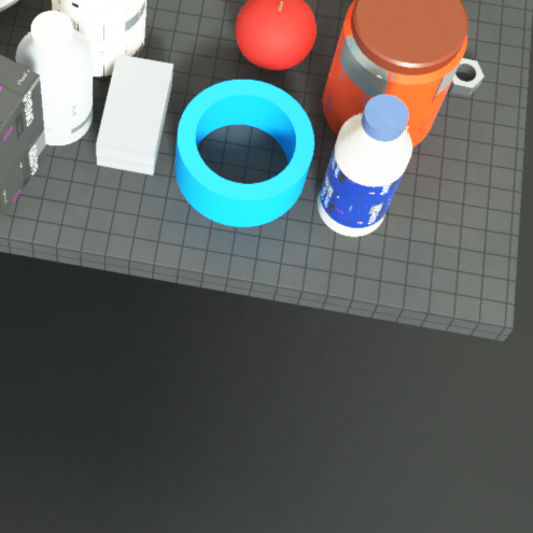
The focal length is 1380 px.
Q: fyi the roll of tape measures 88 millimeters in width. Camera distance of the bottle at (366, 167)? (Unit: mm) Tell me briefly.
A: The camera is 847 millimeters from the bottle at (366, 167).
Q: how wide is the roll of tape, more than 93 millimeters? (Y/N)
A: N
